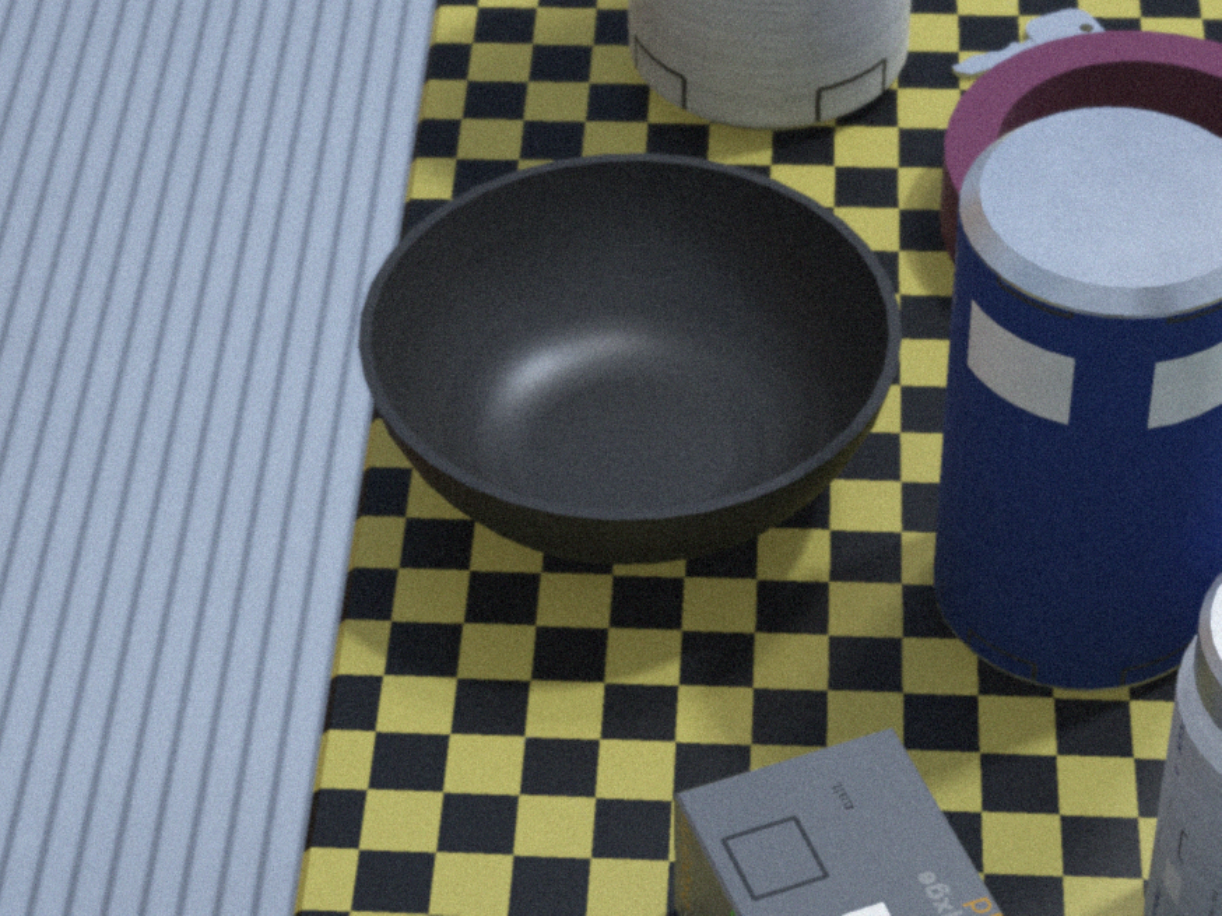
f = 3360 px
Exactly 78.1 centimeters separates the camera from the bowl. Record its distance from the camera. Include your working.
Distance from the camera = 78.1 cm (given)
Answer: 78.1 cm
